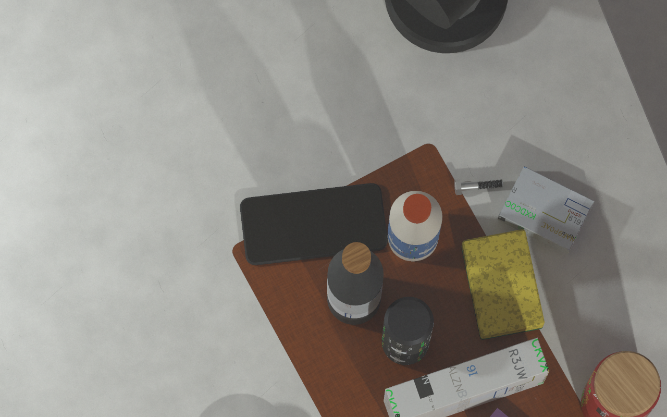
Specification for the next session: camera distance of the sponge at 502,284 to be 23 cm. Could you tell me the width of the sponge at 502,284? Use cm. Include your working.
Distance ≈ 317.7 cm
Opposite edges: (470, 291), (535, 277)
Apparent span = √((535 - 470)² + (291 - 277)²) = 66 px
Focal length ≈ 2870 px
Real span = distance · apparent span / focal length = 317.7 · 66 / 2870 = 7.3 cm
